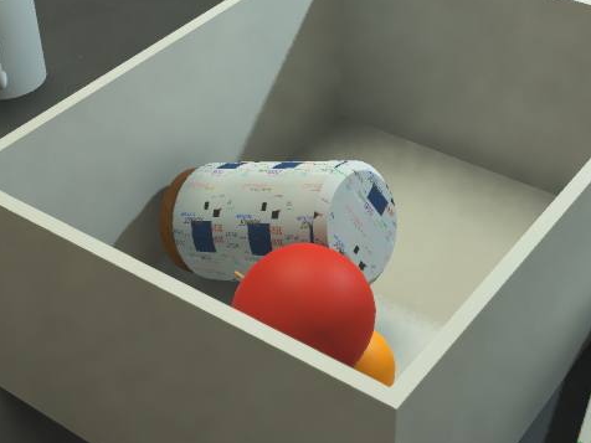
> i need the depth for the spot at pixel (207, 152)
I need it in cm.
About 81.4 centimeters
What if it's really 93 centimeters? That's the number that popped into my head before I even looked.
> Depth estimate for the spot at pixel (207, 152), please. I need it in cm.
About 81.4 centimeters
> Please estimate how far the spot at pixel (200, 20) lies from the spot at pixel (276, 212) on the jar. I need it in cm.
About 15.8 centimeters
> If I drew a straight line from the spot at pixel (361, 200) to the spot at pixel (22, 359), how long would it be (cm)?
About 23.2 centimeters
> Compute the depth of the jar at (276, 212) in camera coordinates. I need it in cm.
About 68.8 centimeters
